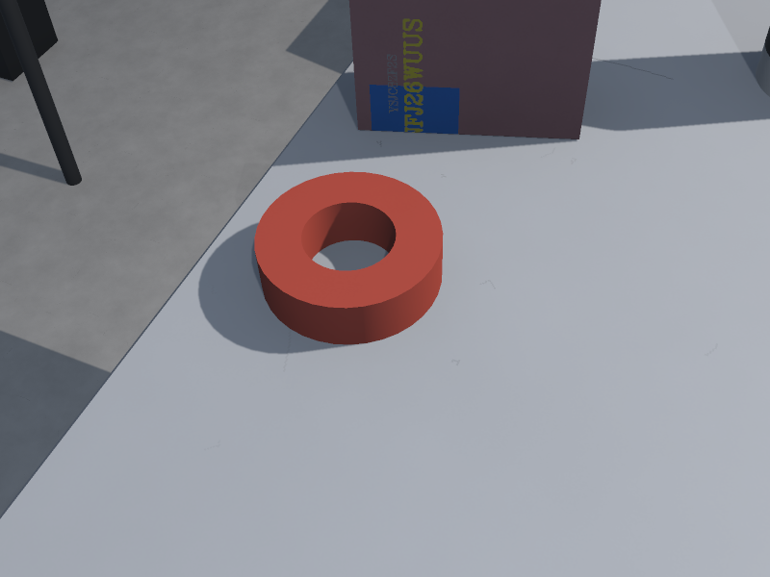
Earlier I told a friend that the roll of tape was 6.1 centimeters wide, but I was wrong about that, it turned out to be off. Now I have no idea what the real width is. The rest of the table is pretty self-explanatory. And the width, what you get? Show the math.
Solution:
Depth ≈ 31.4 cm
Edges: (256, 258), (442, 258)
Span in the image = 442 − 256 = 186 px
Focal length ≈ 950 px
True span = depth × span in the image ÷ focal length = 31.4 × 186 ÷ 950 = 6.1 cm
